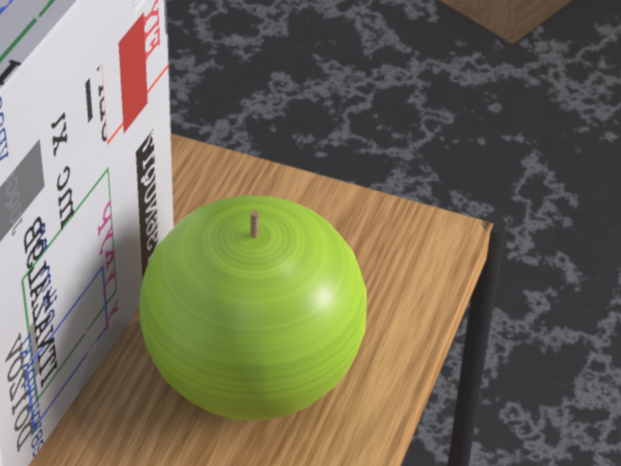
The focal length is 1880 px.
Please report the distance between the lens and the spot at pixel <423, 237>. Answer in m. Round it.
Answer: 0.7m
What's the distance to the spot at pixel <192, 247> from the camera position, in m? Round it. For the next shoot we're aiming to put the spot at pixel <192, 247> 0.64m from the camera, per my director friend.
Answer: 0.6m
